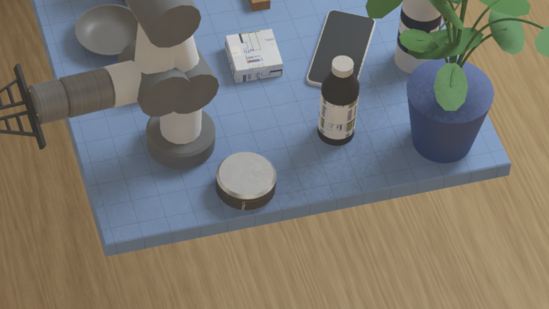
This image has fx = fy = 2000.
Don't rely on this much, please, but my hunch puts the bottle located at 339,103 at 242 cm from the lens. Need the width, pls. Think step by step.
Depth ≈ 283.4 cm
Opposite edges: (320, 98), (357, 102)
Size in pixels = √((357 - 320)² + (102 - 98)²) = 37 px
Physical size = depth × size in pixels / focal length = 283.4 × 37 / 2000 = 5.2 cm
